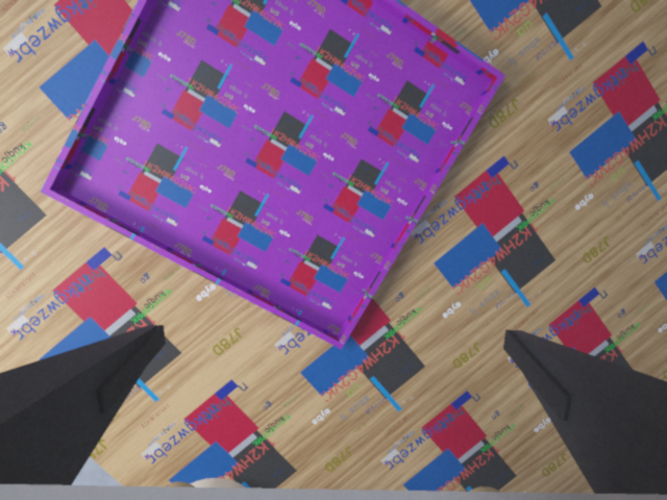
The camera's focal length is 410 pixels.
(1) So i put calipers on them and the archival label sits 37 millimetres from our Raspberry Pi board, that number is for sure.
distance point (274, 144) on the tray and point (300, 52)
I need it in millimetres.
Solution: 75
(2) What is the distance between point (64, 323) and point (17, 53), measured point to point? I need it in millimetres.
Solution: 212
